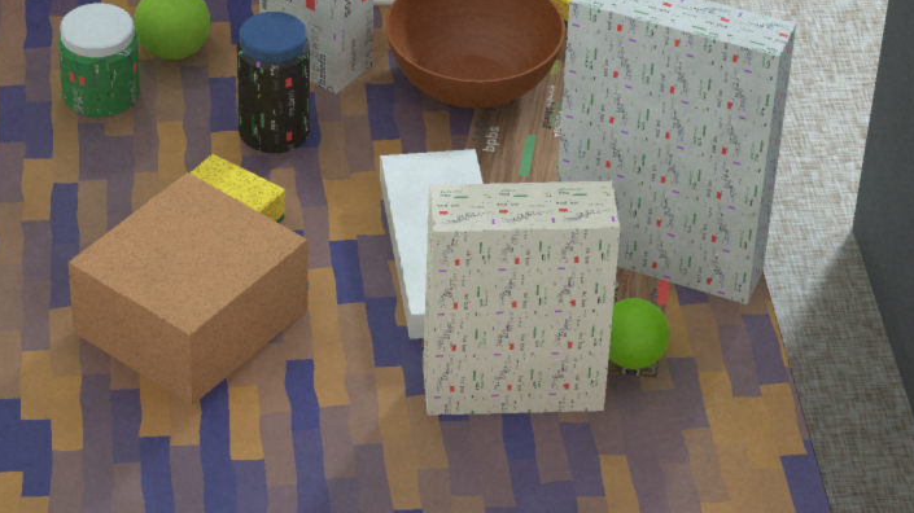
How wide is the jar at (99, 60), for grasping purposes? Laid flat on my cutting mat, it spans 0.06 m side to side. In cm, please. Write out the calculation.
Actual size: about 6.0 cm (from the question)
There's nothing to calculate: the width is 6.0 cm.
